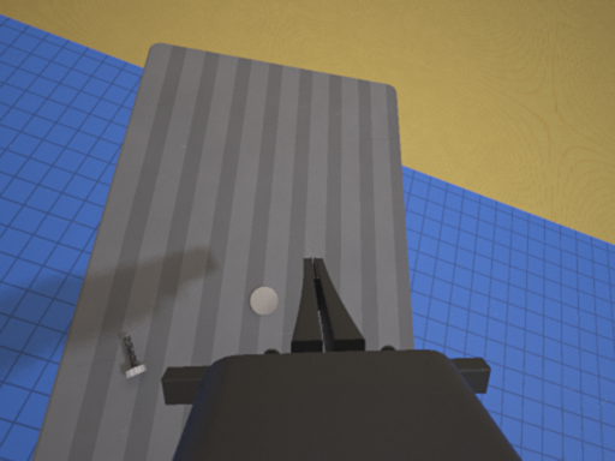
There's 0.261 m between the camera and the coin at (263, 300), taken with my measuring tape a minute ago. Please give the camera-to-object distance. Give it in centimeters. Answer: 26.1 cm
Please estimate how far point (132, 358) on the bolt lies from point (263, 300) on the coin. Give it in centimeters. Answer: 10.3 cm
